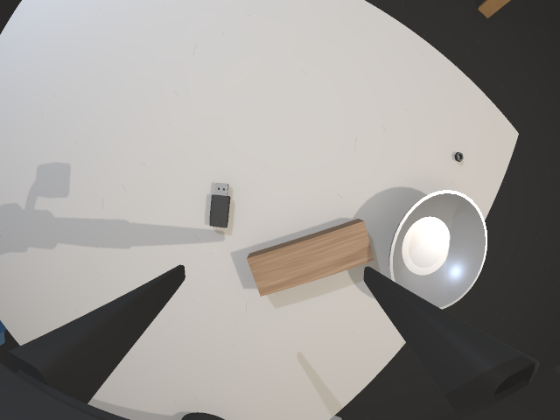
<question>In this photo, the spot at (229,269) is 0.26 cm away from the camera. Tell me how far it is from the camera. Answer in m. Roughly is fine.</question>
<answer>About 0.26 m, going by the photo. Is 0.26 cm a typo?</answer>
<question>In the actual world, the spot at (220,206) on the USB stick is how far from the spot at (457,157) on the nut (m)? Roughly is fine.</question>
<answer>Estimated: 0.26 m.</answer>
